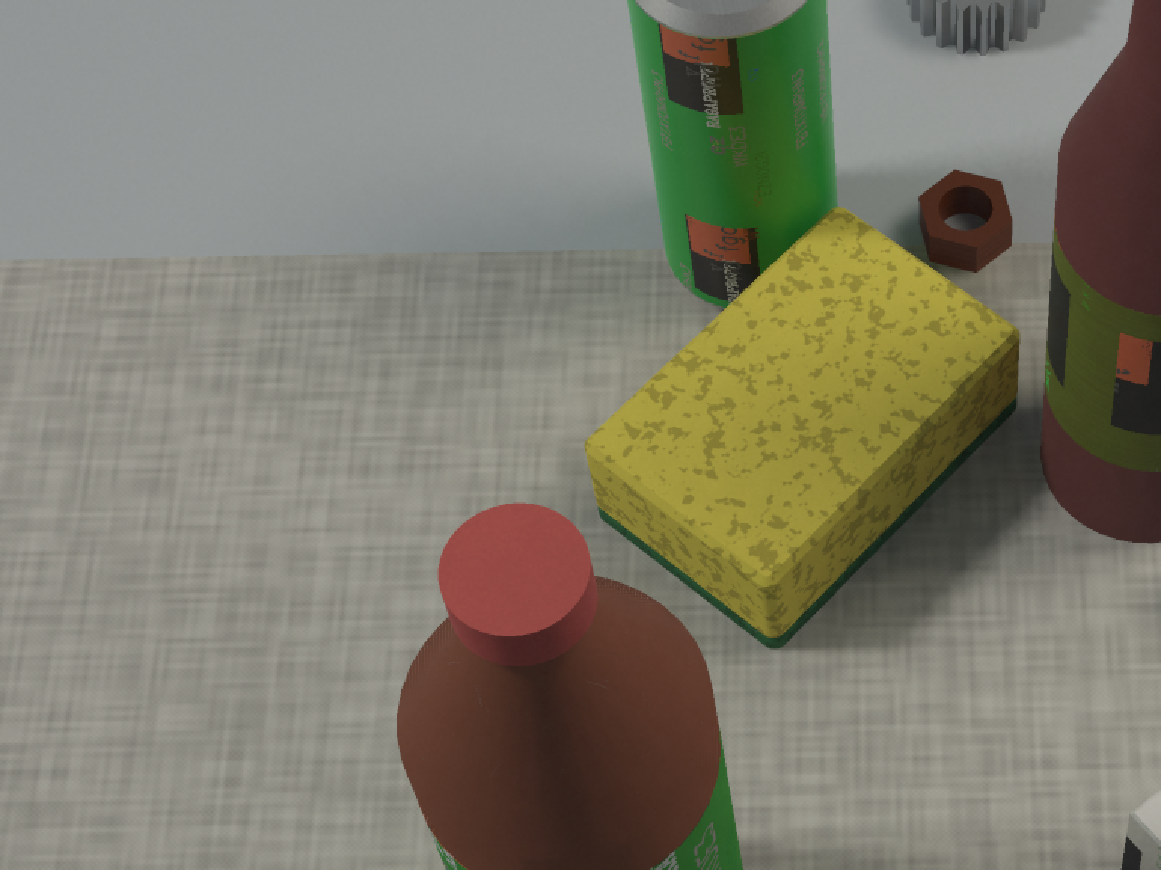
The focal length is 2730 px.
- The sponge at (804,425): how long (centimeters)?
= 11.4
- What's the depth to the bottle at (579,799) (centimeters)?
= 57
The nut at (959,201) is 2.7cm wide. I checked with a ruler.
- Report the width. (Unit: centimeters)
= 2.7
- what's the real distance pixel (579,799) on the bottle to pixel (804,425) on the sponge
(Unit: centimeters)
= 21.4
